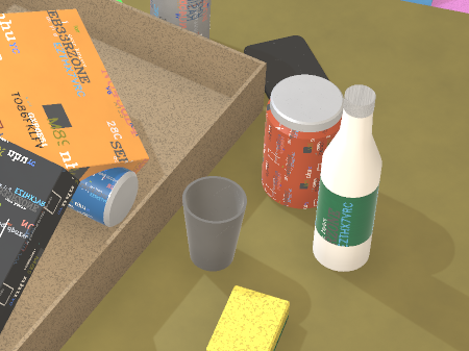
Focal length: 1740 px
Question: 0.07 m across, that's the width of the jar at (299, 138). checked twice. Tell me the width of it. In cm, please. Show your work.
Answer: Physical size = 7.0 cm (as stated)
So the width is 7.0 cm.
